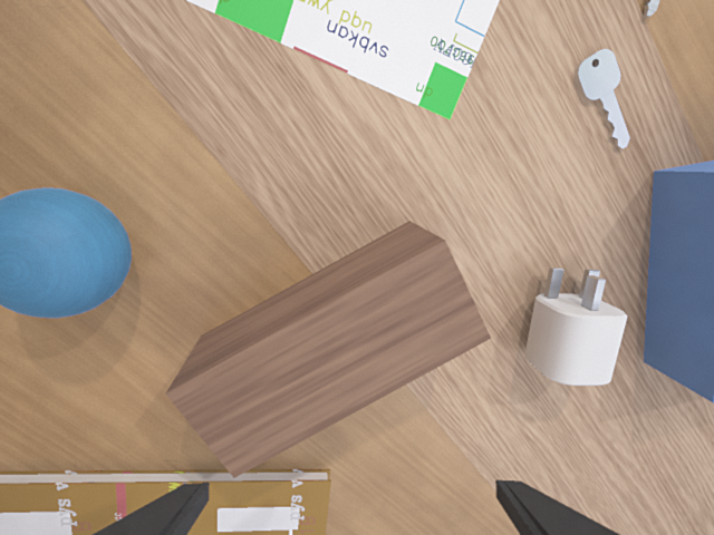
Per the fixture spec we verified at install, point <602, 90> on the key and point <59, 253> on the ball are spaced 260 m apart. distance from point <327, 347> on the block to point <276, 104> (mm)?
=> 117 mm.
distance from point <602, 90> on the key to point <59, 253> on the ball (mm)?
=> About 258 mm, going by the photo. Is 260 m a typo?
